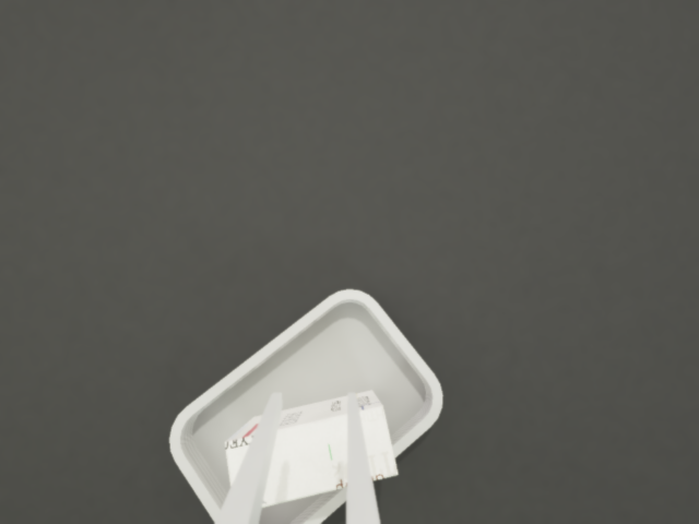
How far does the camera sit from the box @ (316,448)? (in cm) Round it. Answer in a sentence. I'd estimate 16 cm.
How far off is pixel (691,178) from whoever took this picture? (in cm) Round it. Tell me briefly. Estimated at 25 cm.
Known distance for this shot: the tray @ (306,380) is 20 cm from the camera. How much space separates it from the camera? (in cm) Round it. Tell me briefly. From what you told me, 20 cm.
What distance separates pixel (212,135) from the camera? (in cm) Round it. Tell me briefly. 23 cm from the camera.
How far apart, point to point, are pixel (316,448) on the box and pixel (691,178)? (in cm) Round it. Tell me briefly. Straight line: 26 cm.
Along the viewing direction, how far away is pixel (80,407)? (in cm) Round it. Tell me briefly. Depth: 20 cm.
